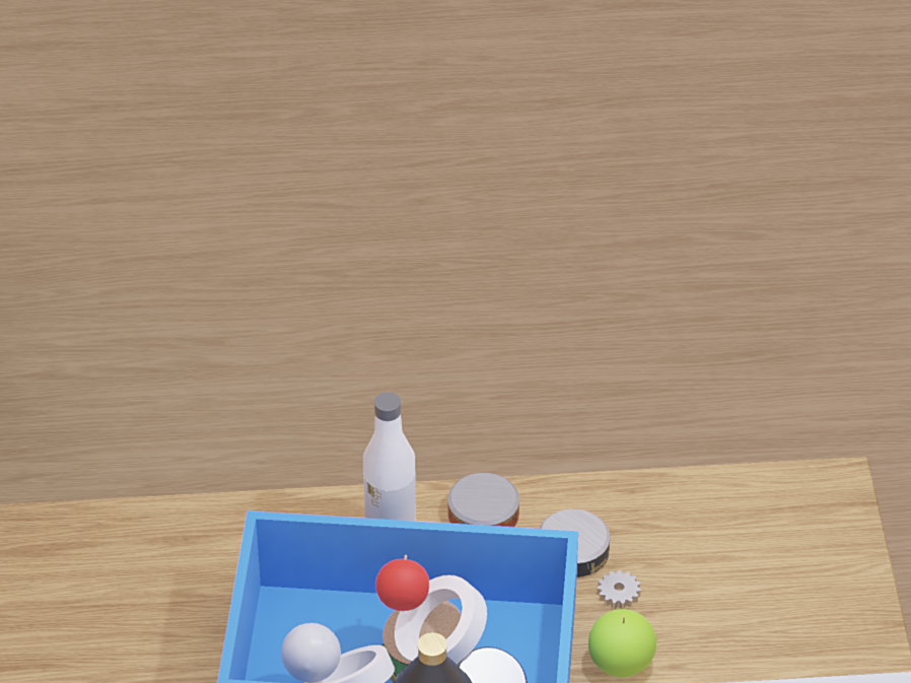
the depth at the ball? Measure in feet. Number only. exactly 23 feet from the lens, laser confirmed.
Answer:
23
